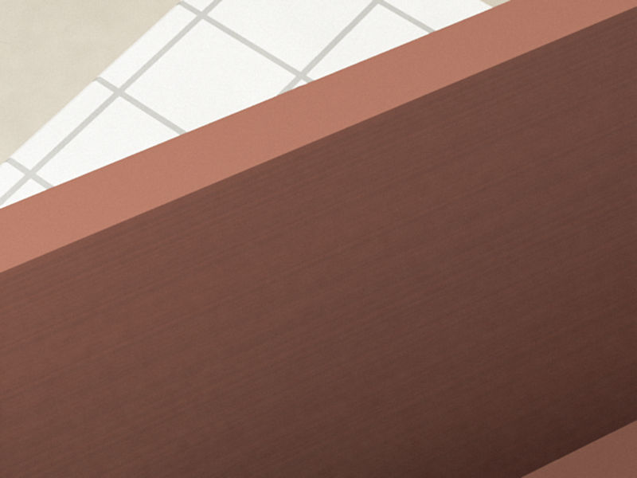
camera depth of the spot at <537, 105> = 38.4 centimeters
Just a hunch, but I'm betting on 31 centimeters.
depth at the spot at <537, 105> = 38.4 centimeters
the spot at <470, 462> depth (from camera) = 52.2 centimeters
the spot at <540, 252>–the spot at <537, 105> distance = 6.4 centimeters
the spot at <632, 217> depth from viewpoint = 45 centimeters
